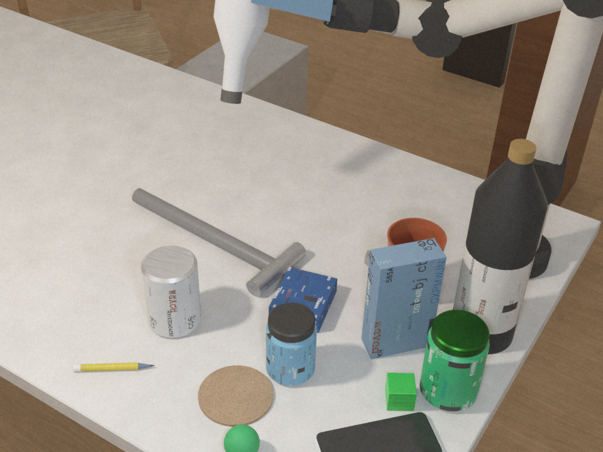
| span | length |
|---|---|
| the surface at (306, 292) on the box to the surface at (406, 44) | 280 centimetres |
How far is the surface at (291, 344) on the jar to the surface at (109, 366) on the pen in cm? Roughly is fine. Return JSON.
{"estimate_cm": 25}

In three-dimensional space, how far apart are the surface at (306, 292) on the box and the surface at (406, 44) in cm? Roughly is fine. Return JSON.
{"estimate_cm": 280}

